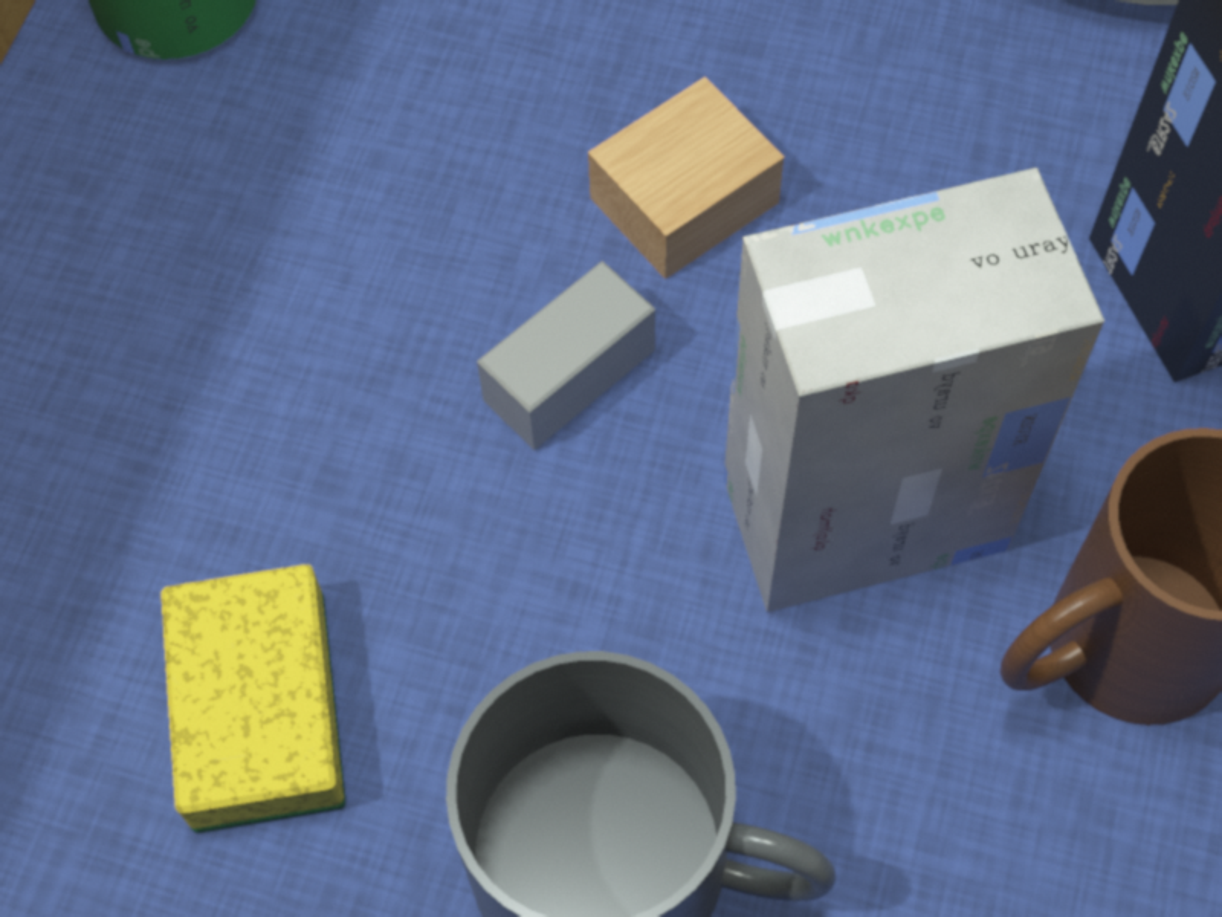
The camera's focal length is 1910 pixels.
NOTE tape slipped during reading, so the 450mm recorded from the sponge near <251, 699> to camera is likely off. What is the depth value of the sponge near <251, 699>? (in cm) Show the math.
Real size ≈ 5.8 cm
Opposite edges: (169, 707), (333, 690)
Apparent size = √((333 - 169)² + (707 - 690)²) = 165 px
Depth = focal length × real size / apparent size = 1910 × 5.8 / 165 = 67.1 cm
